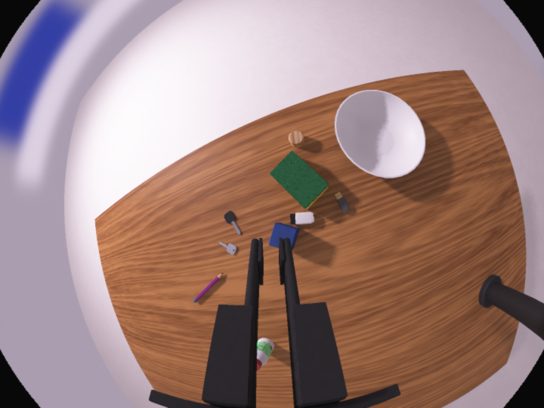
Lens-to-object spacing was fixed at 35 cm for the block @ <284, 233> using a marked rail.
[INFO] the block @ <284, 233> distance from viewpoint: 35 cm.
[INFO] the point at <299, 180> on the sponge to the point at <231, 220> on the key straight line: 17.8 cm.
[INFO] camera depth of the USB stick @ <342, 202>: 35.7 cm.
